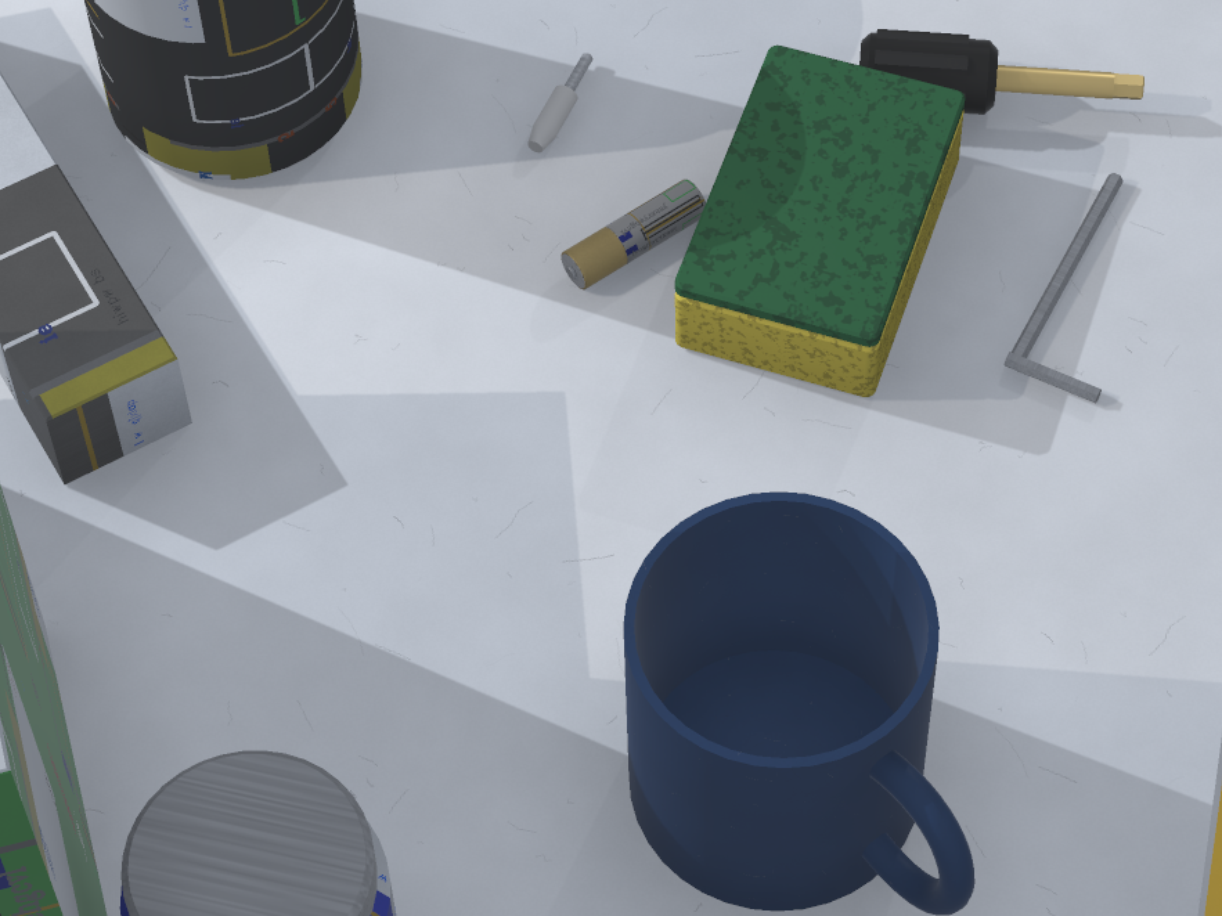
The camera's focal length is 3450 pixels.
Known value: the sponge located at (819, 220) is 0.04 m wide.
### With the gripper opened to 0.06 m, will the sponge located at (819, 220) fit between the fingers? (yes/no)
yes

